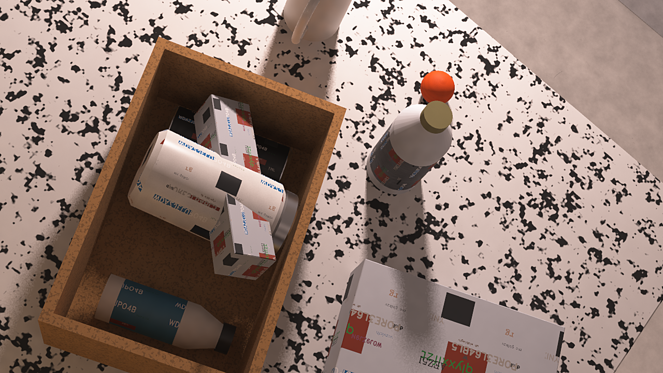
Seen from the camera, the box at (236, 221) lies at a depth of 89cm.
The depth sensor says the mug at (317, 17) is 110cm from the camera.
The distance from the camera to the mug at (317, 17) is 110cm.
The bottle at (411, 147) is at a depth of 100cm.
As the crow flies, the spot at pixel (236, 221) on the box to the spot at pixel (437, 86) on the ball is 34cm.
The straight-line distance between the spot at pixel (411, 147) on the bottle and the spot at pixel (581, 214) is 28cm.
